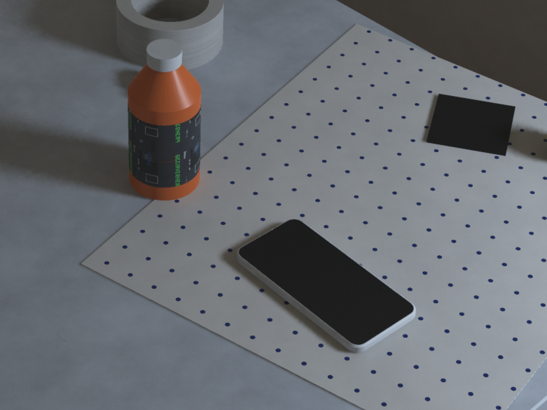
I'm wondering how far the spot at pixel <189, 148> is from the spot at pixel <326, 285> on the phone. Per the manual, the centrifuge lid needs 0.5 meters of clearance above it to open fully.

0.18 meters.

